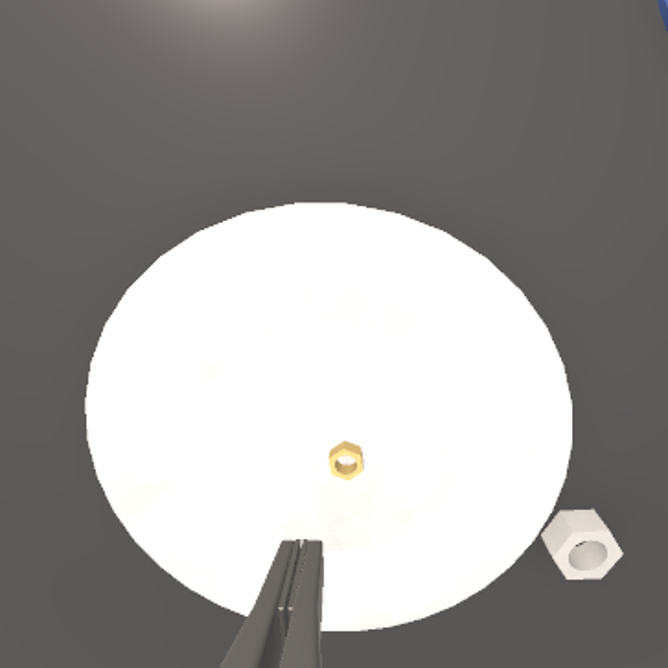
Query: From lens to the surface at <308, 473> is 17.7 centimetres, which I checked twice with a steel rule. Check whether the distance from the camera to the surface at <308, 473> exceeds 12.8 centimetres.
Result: yep
